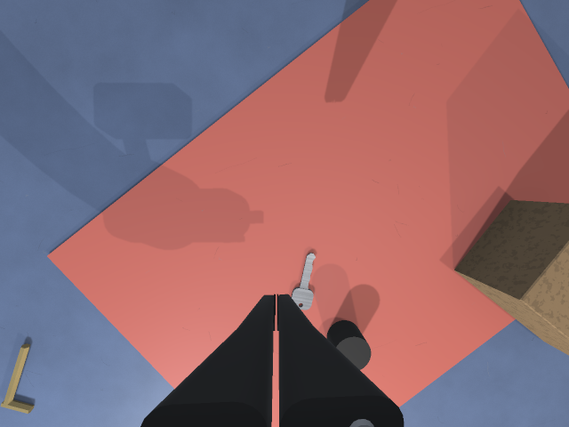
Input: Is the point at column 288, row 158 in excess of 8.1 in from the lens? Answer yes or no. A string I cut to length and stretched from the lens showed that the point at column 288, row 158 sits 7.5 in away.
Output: No
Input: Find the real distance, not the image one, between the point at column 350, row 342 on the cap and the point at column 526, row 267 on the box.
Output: 4.9 in
